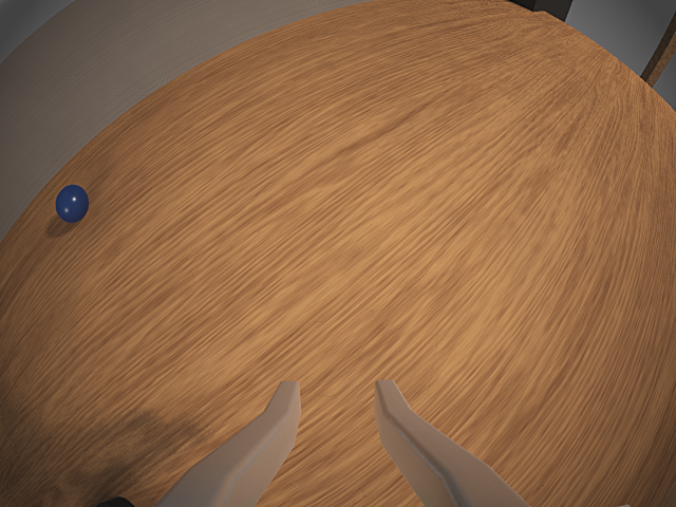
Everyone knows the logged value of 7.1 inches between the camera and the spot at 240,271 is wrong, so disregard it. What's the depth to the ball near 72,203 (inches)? 8.2 inches
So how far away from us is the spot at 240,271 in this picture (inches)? 8 inches
